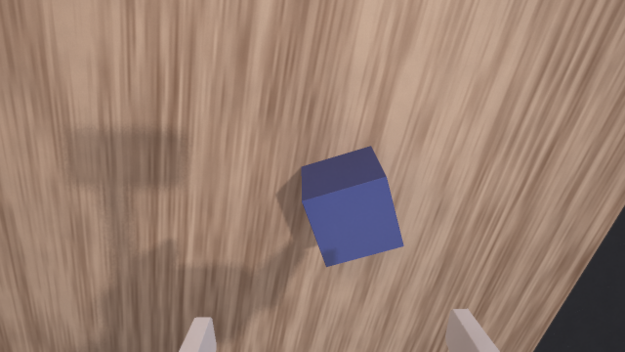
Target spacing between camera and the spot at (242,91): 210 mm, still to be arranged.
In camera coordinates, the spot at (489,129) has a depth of 279 mm.
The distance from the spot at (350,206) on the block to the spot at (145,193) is 169 mm.
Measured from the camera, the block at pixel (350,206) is 239 mm away.
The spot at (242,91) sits 261 mm from the camera.
